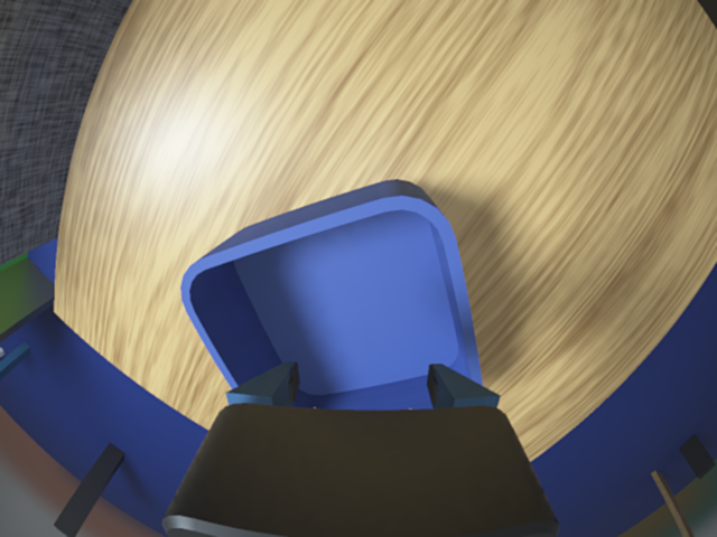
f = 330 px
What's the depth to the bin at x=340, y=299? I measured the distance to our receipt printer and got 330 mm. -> 290 mm
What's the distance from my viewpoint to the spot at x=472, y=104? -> 223 mm
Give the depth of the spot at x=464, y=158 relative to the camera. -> 239 mm
